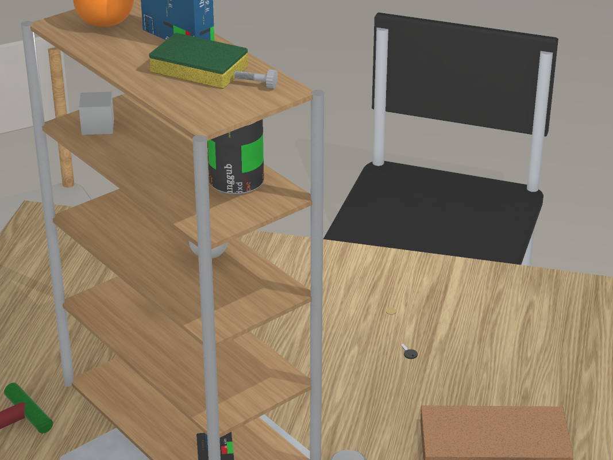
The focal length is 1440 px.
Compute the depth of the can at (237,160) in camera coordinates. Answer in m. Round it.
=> 1.9 metres
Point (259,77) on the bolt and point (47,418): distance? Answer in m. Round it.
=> 0.7 metres
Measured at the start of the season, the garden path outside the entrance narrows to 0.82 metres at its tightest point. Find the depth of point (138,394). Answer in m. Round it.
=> 2.3 metres
